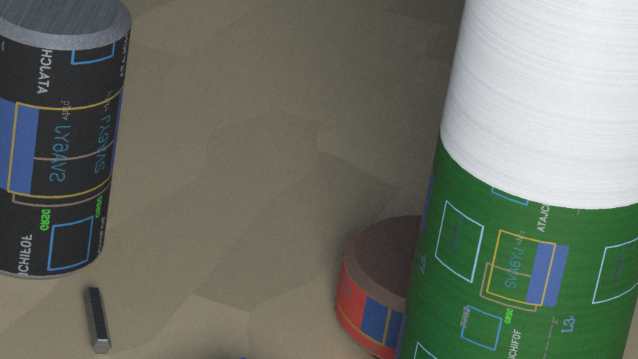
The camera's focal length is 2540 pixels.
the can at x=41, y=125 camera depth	42.3 inches.
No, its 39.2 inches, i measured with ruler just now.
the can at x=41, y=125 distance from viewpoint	39.2 inches.
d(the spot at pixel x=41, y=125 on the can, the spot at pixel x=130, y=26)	2.1 inches.
